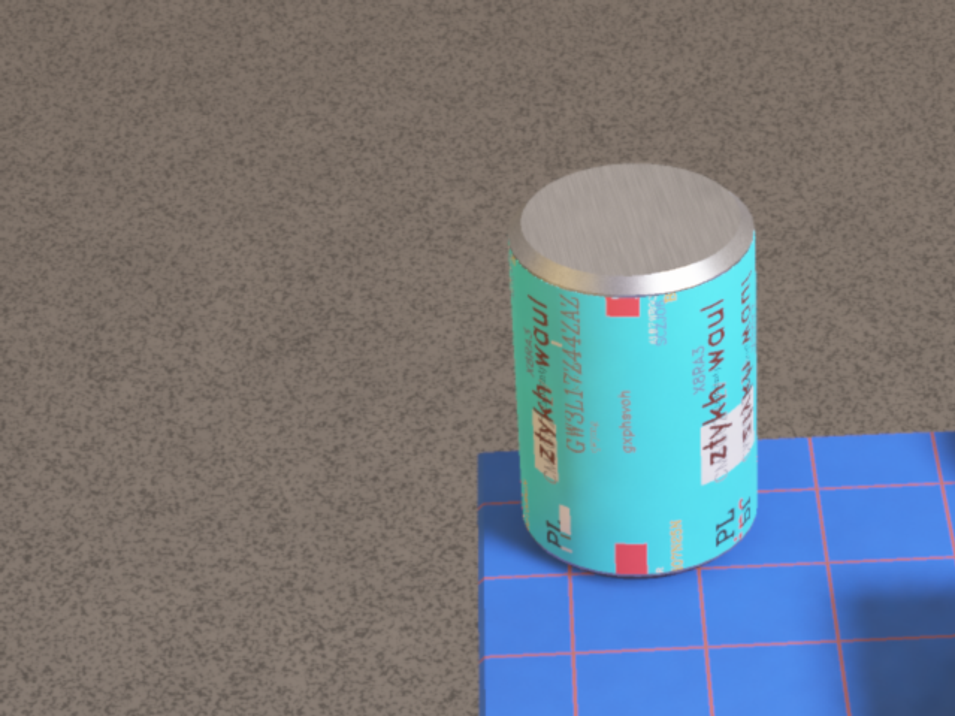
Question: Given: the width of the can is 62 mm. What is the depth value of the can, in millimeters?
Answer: roughly 907 mm

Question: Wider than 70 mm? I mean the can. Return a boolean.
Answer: false

